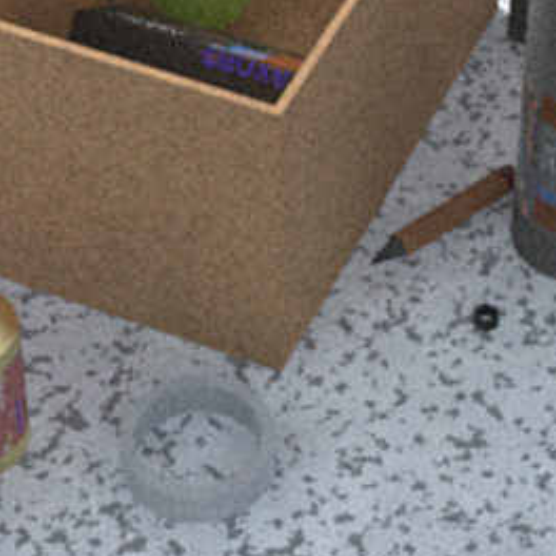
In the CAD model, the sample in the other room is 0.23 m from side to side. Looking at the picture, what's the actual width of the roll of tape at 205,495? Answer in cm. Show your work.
Depth ≈ 150.2 cm
Edges: (121, 448), (274, 448)
Size in the image = 274 − 121 = 153 px
Focal length ≈ 2540 px
True size = depth × size in the image / focal length = 150.2 × 153 / 2540 = 9.0 cm
